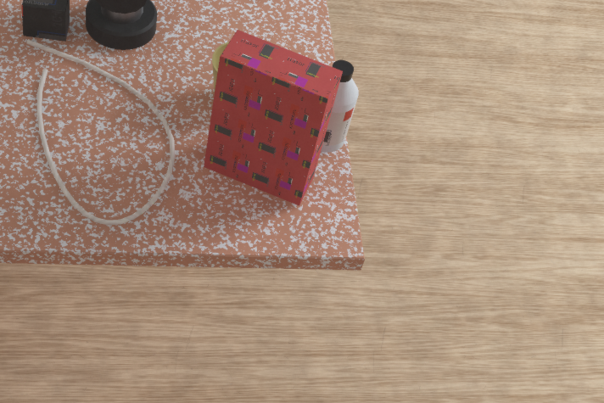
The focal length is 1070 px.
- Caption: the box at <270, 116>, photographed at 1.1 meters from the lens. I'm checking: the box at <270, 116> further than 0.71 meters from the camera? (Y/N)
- Y
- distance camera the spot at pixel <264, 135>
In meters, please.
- 1.12 meters
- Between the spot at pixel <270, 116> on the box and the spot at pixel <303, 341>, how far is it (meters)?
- 0.63 meters
